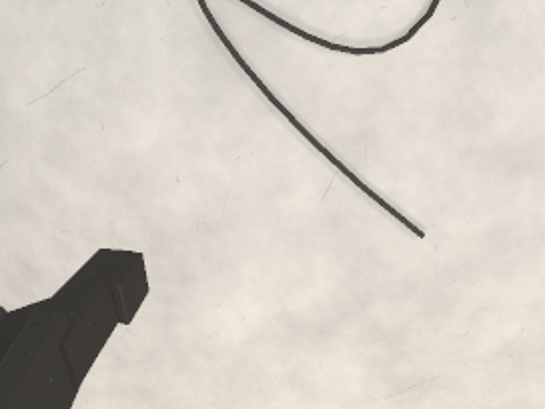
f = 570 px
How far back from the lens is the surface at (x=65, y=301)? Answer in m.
About 0.11 metres.

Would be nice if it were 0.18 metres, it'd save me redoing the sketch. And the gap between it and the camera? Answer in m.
It's about 0.11 metres away.

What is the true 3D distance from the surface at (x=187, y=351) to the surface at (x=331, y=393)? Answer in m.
I get 0.13 metres.

